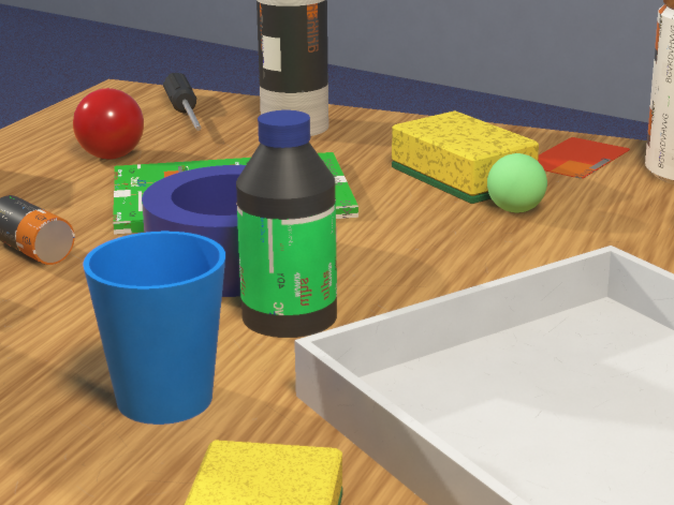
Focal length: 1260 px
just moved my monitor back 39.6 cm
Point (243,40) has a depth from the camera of 473.3 cm.
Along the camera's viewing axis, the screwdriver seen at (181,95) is 114.3 cm out.
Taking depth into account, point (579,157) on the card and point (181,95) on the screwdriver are 36.3 cm apart.
